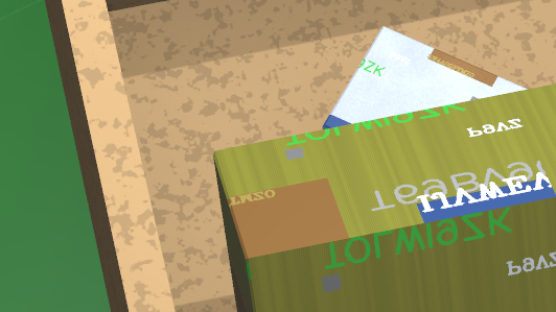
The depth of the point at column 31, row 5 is 112.8cm.
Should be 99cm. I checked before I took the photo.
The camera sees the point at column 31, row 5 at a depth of 99cm.
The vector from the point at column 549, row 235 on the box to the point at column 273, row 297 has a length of 7.8cm.
